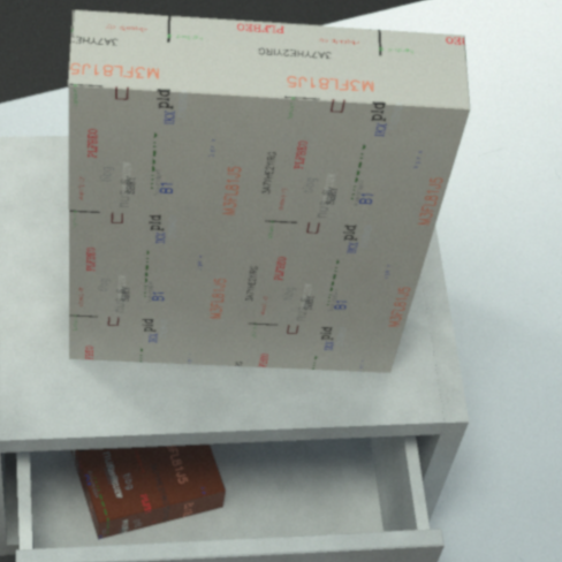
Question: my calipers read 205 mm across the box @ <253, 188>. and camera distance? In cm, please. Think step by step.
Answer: Physical size = 20.5 cm (your figure)
Opposite edges: (69, 184), (440, 207)
Apparent size = sqrt((440 - 69)**2 + (207 - 184)**2) = 372 px
Focal length ~ 1800 px
Depth = focal length * physical size / apparent size = 1800 * 20.5 / 372 = 99.2 cm
